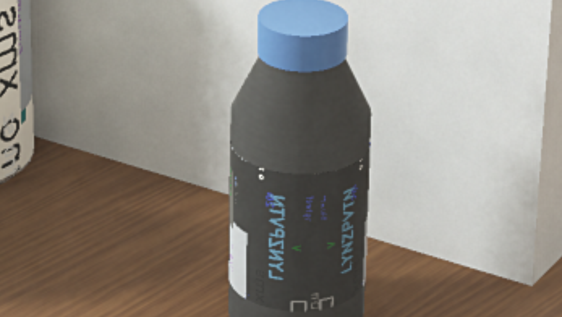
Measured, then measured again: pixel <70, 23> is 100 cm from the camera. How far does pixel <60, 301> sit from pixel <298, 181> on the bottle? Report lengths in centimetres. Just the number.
10.4
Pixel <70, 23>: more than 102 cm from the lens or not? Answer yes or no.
no
